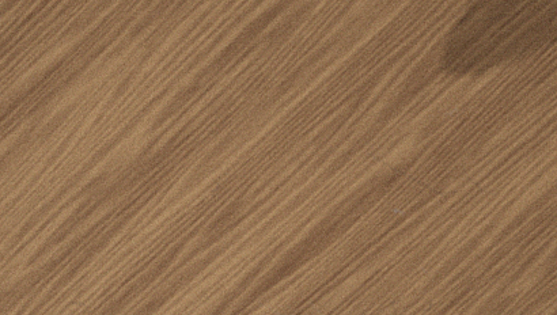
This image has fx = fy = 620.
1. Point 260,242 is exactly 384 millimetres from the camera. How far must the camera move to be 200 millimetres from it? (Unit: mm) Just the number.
184
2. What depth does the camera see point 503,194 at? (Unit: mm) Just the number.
366
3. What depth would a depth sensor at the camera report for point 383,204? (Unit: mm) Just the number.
373
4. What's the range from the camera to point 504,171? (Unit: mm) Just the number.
363
